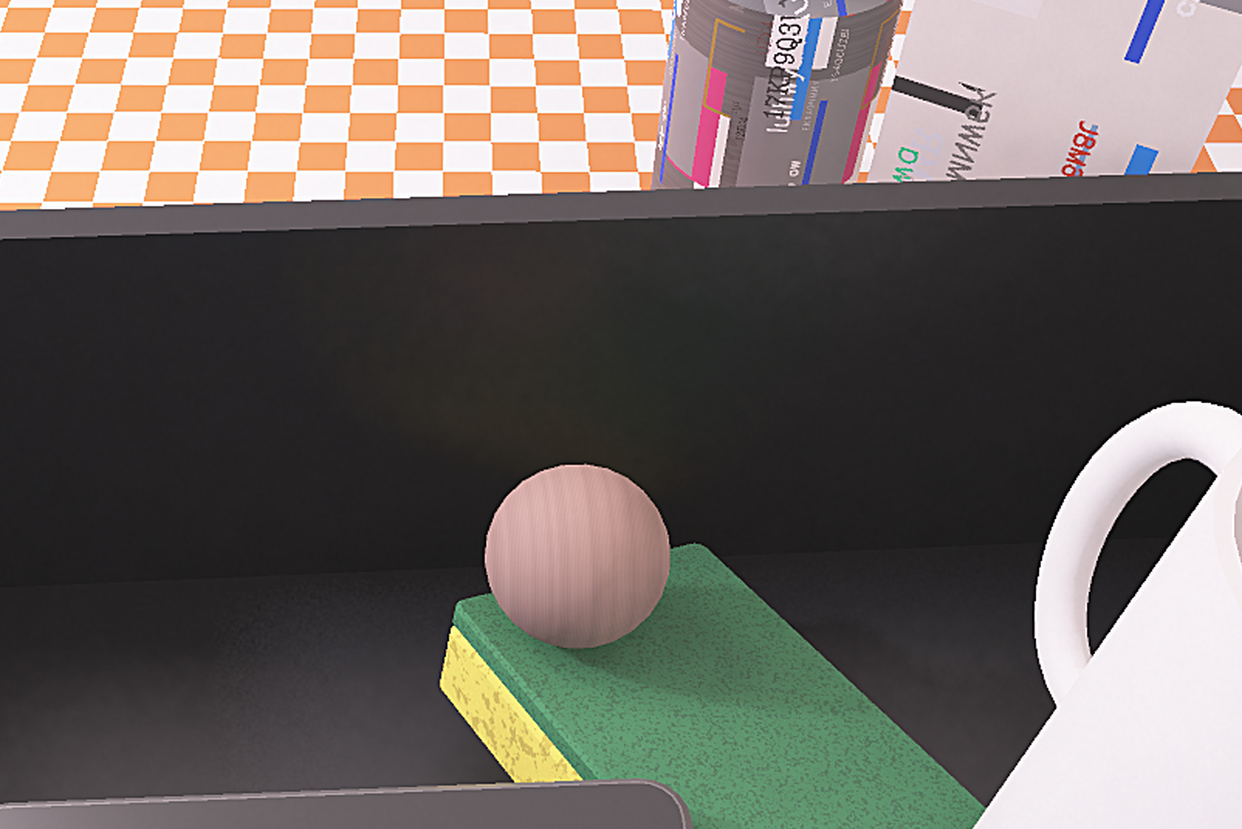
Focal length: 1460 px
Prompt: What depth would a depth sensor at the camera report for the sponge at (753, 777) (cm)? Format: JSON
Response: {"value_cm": 29.8}

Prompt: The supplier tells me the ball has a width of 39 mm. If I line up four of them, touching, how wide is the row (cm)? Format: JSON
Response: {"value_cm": 15.6}

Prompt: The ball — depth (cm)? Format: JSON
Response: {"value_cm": 29.9}

